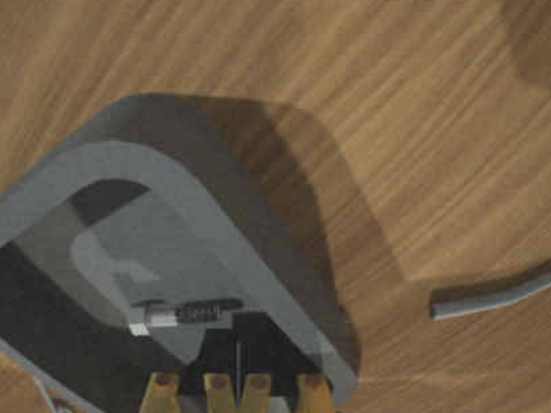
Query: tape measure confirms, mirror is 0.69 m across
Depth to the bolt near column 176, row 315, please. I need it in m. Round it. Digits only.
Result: 0.11
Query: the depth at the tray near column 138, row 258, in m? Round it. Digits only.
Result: 0.11
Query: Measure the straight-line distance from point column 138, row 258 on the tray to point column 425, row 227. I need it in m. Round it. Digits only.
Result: 0.09
